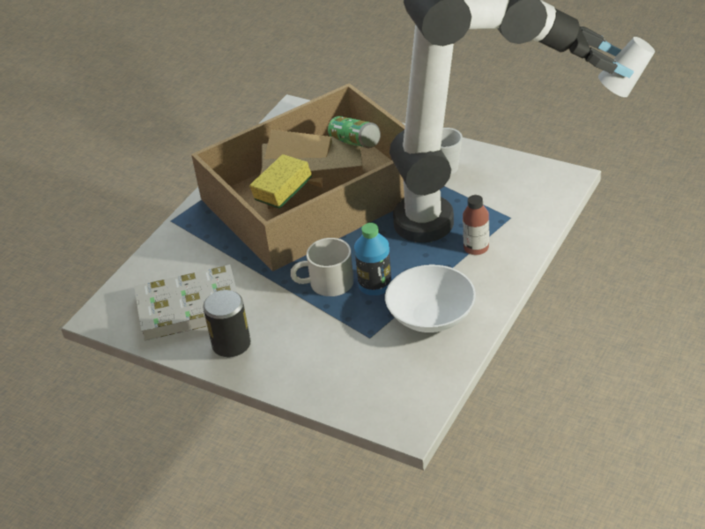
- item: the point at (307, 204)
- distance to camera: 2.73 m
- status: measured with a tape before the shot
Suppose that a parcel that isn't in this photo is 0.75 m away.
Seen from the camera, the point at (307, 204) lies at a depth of 2.73 m.
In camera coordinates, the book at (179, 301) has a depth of 2.69 m.
